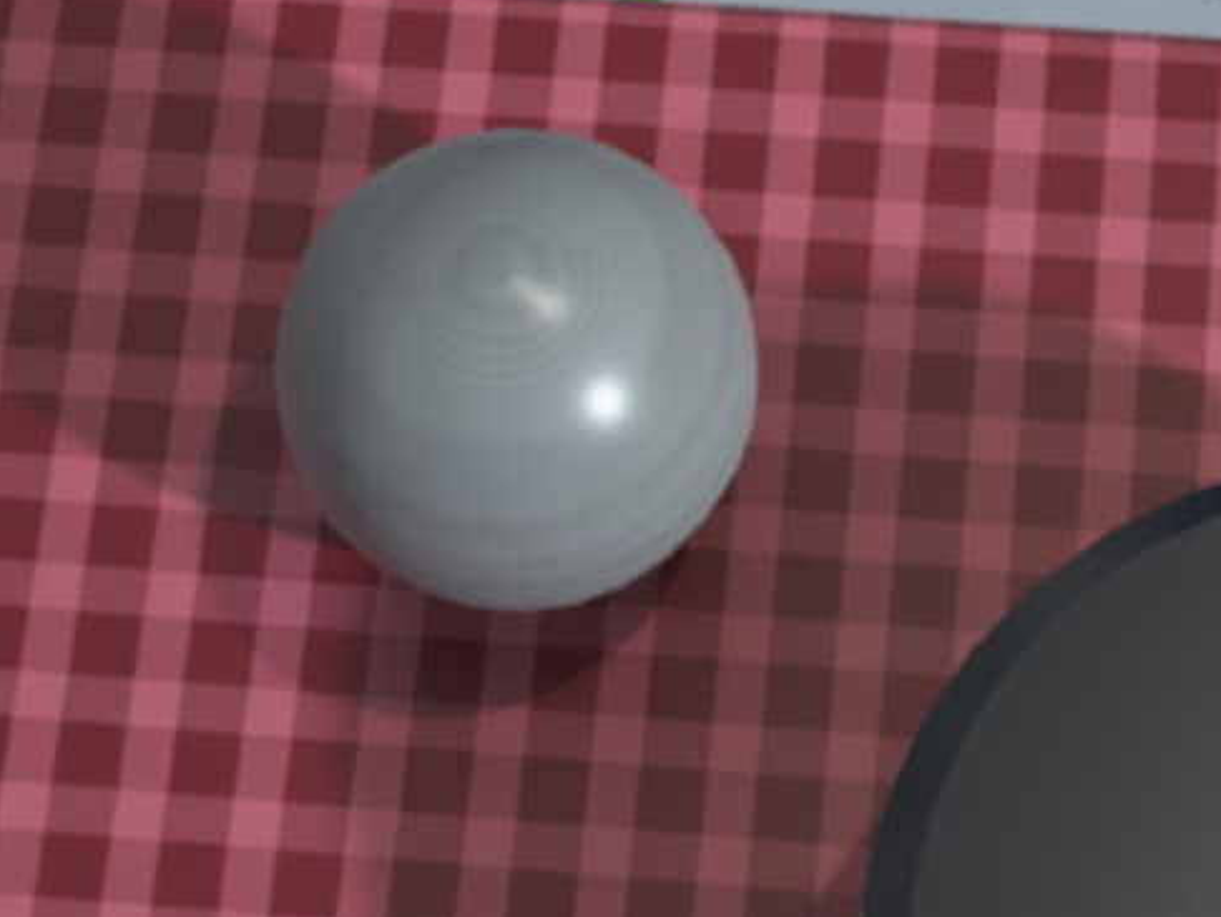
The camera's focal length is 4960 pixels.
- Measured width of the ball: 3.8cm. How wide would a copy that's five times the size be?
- 19cm.
